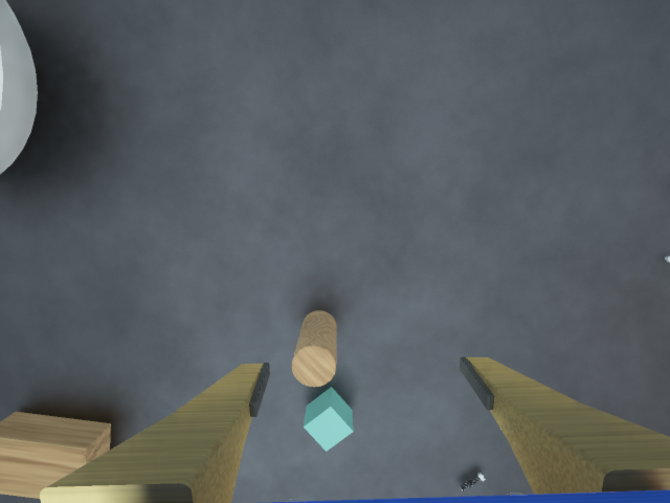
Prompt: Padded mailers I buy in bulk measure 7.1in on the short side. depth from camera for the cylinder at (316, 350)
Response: Roughly 8.7in from the viewpoint.

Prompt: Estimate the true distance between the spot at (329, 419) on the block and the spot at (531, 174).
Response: About 9.8in.

